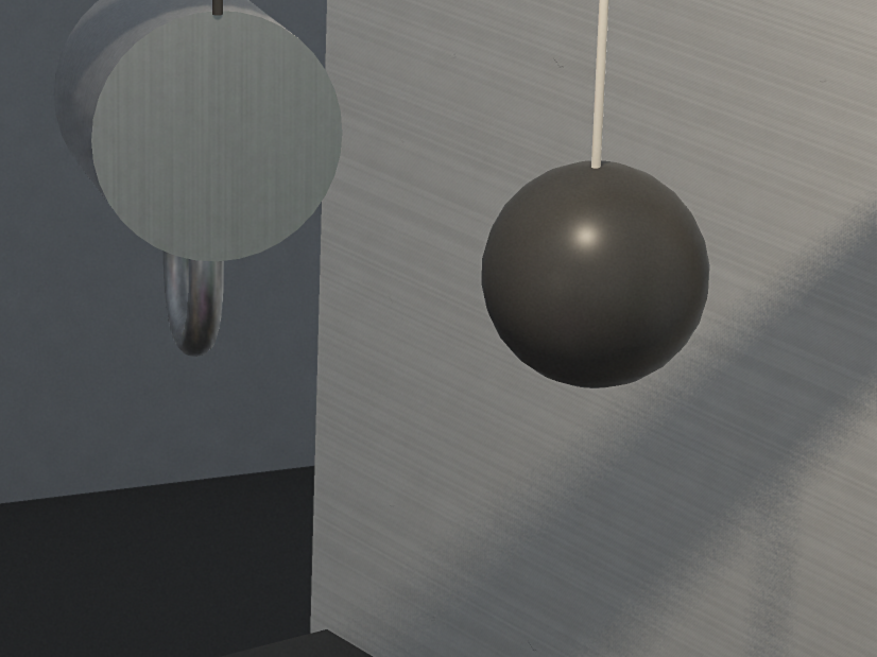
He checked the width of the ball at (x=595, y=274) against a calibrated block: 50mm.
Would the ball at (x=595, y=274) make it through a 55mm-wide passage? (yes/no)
yes
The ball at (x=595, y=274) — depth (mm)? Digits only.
826
